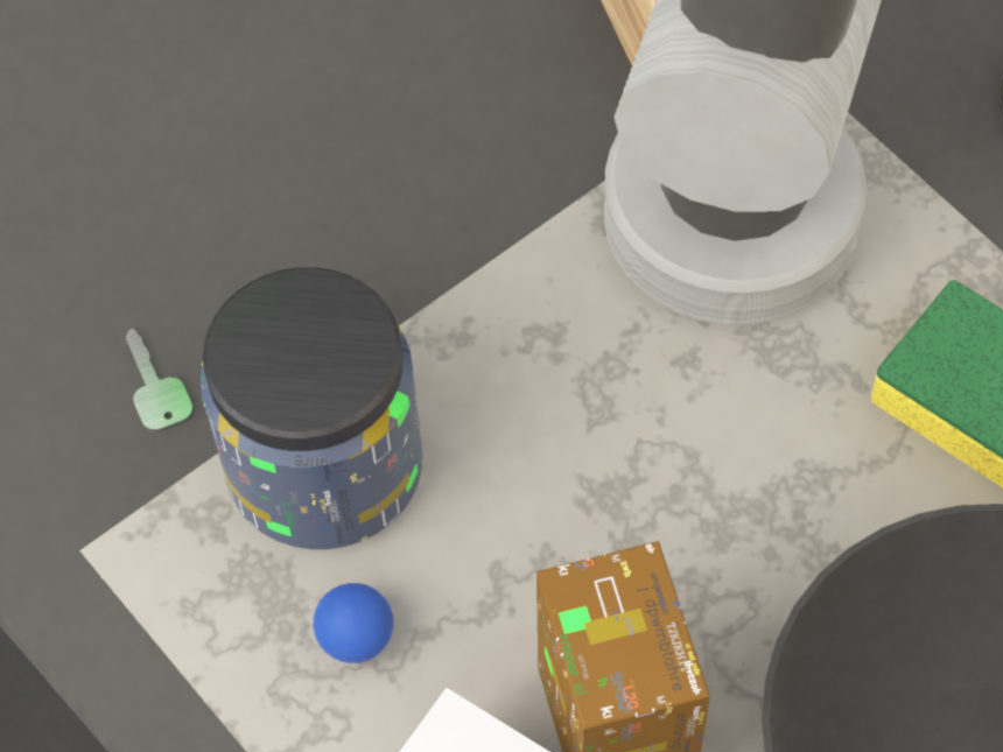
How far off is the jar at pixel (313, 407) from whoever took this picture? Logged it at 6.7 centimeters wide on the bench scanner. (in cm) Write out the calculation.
True size = 6.7 cm (as stated)
Edge pixels: (210, 423), (416, 393)
Apparent size = √((416 - 210)² + (423 - 393)²) = 208 px
Focal length ≈ 2240 px
Depth = focal length × true size / apparent size = 2240 × 6.7 / 208 = 72.2 cm
